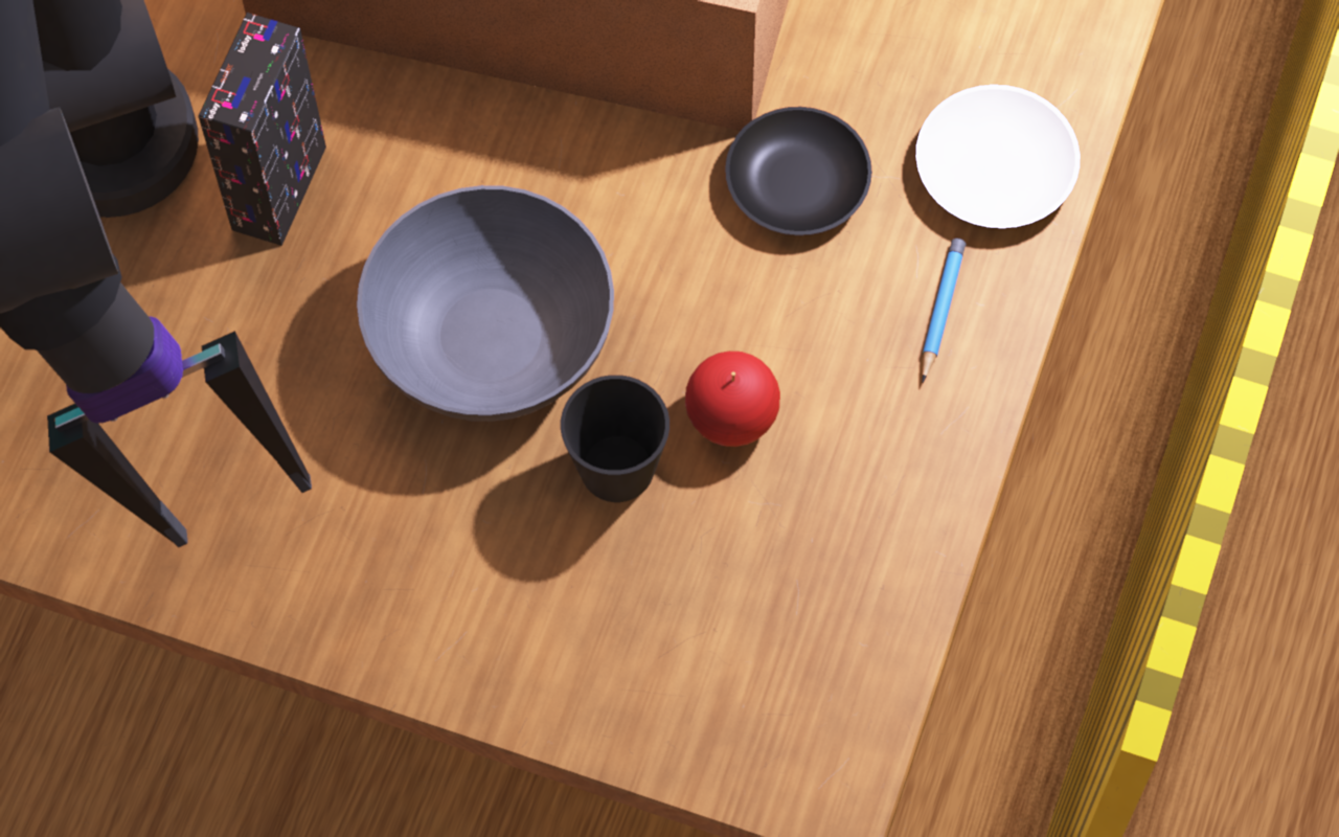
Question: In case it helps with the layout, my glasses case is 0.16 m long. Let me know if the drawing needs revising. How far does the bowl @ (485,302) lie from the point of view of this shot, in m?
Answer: 2.21

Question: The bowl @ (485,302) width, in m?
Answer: 0.18

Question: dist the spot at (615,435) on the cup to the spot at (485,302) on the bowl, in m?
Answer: 0.14

